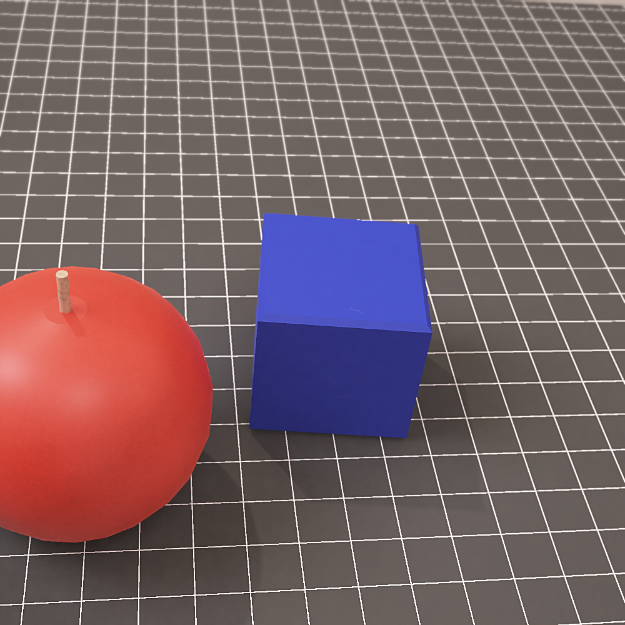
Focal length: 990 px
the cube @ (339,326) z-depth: 24.6 cm
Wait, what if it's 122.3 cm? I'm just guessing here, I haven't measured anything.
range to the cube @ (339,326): 24.6 cm
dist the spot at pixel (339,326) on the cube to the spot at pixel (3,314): 8 cm
